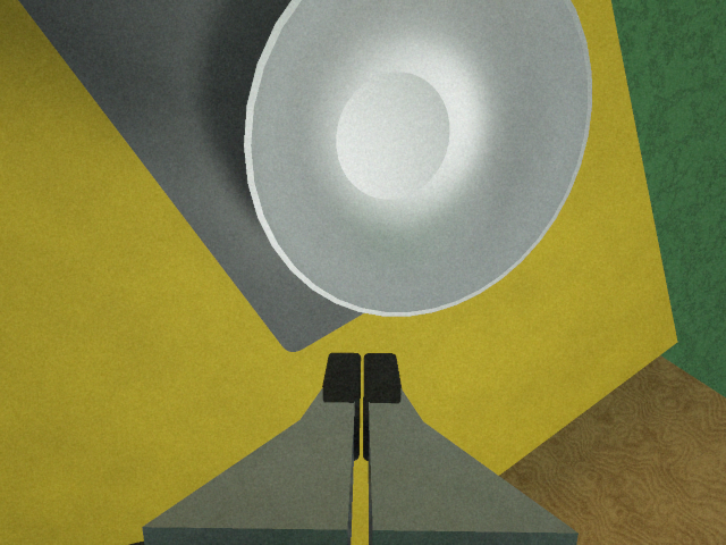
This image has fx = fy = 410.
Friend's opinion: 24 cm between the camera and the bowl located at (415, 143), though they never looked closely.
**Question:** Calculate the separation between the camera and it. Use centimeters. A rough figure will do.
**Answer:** ~27 cm

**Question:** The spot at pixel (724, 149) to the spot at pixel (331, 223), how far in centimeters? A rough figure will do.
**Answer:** ~164 cm

